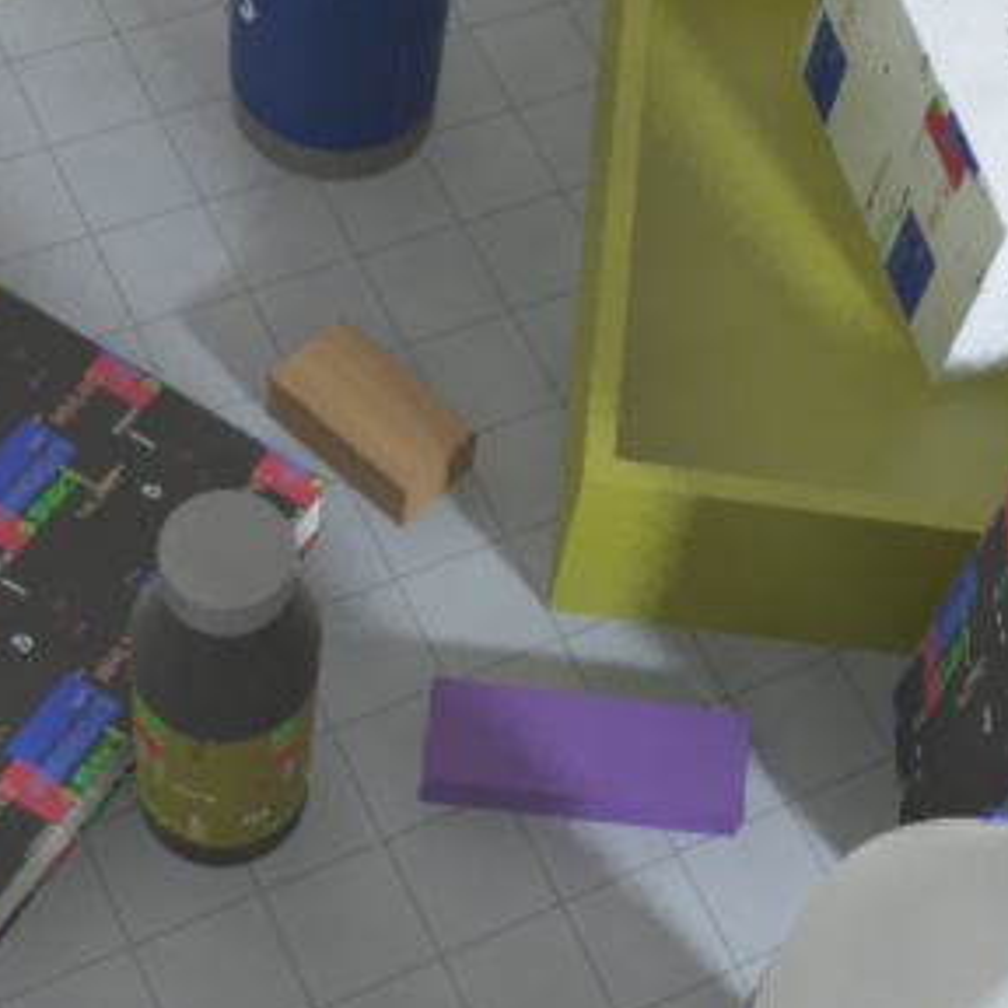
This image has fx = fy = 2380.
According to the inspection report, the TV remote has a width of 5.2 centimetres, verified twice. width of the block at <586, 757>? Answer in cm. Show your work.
Depth ≈ 65.0 cm
Endpoints: (579, 816), (593, 698)
Size in the image = sqrt((593 - 579)^2 + (816 - 698)^2) = 119 px
Real size = depth * size in the image / focal length = 65.0 * 119 / 2380 = 3.2 cm
